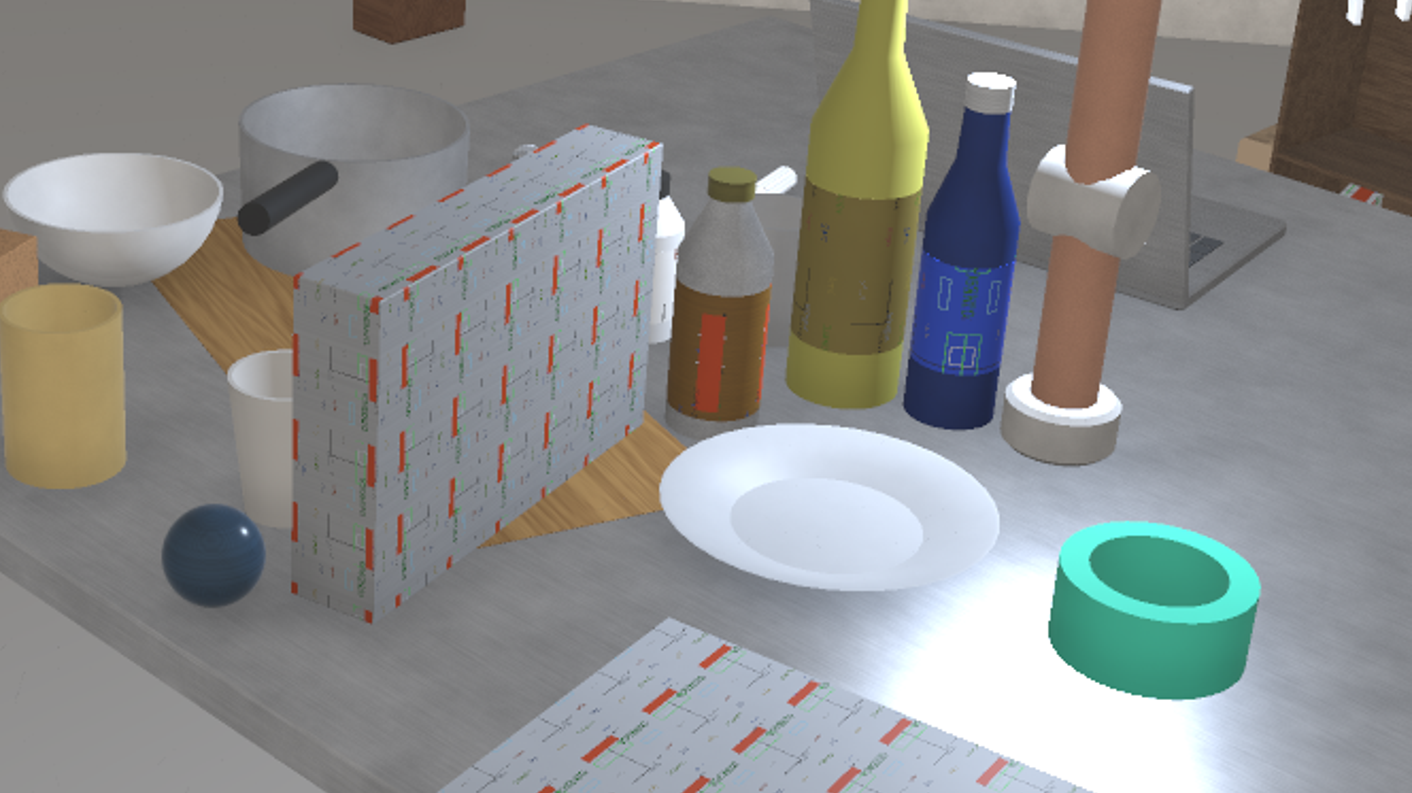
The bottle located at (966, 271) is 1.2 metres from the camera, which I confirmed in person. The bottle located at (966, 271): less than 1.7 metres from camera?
yep
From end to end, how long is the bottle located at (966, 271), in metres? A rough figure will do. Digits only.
0.2
